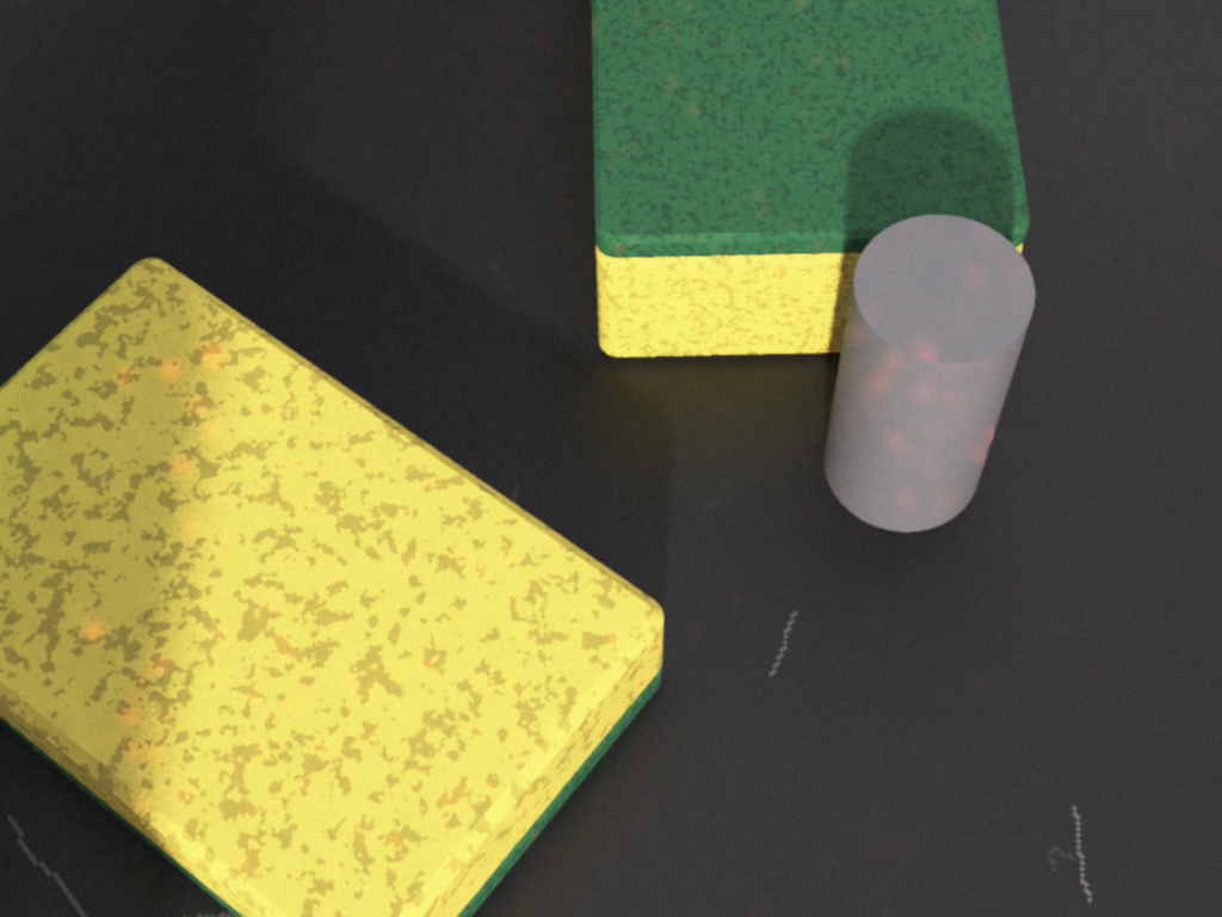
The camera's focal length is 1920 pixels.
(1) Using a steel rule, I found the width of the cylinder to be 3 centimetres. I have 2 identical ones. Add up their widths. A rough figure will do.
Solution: 6 centimetres
